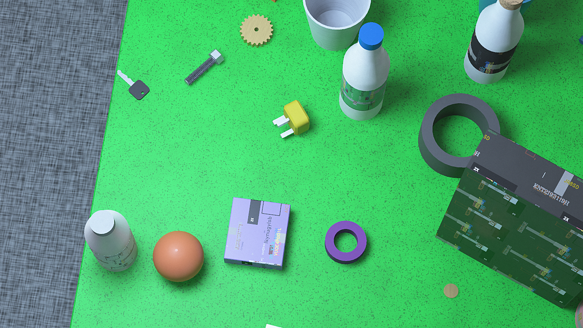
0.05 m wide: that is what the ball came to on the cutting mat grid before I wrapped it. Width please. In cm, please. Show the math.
Physical size ~ 5.0 cm (from the question)
Answer: 5.0 cm
